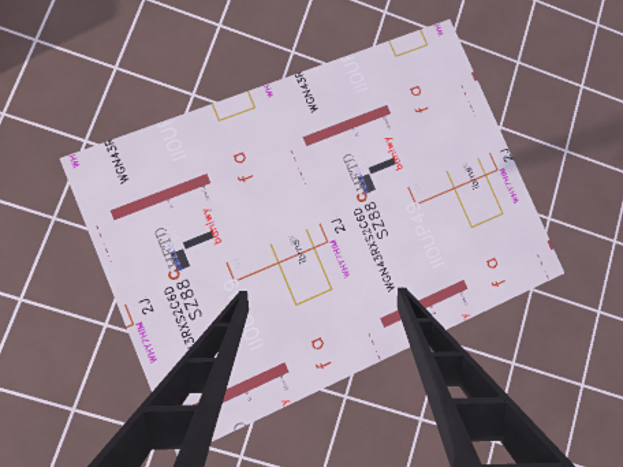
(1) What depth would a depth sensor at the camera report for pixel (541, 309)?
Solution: Approximately 290 mm.
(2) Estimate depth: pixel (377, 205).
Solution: Maybe 286 mm.
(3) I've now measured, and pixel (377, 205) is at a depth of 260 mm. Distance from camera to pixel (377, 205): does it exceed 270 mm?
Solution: No.
